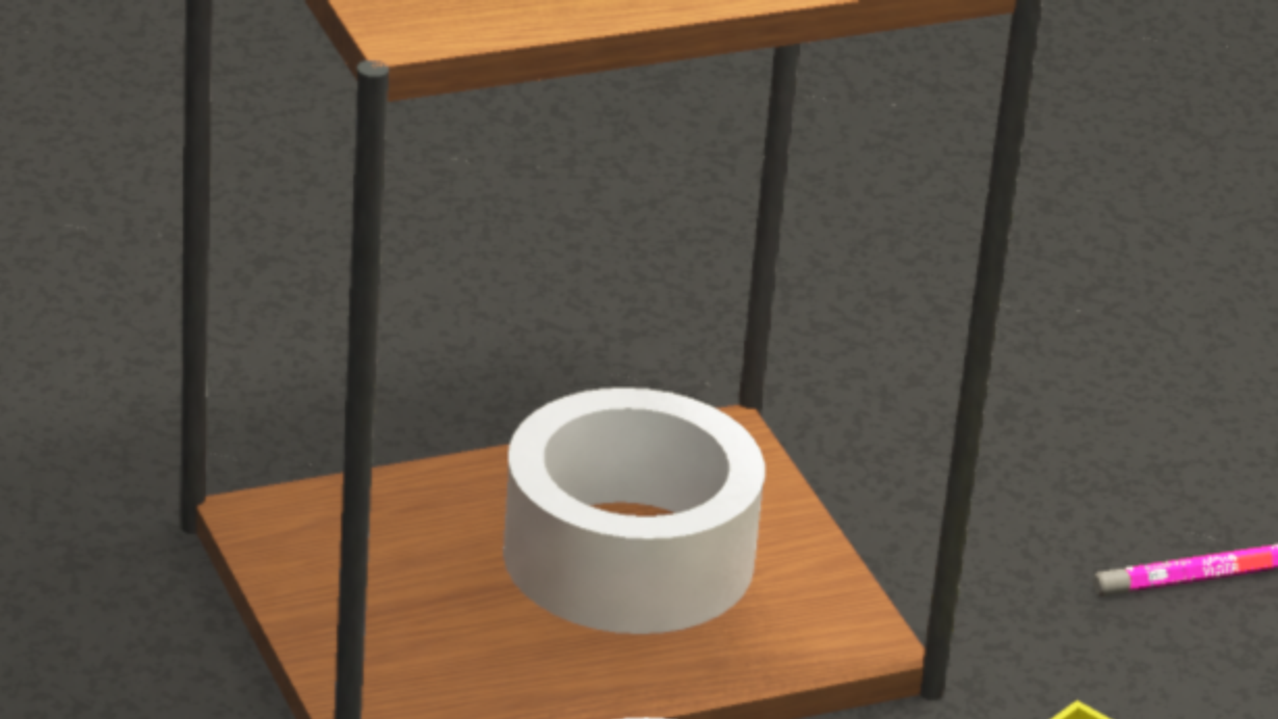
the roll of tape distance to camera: 1.8 m
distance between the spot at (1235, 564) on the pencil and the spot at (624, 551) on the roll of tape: 0.3 m
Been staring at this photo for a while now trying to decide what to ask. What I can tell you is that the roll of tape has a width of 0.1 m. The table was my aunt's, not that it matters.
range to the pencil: 1.9 m
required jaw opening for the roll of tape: 0.1 m
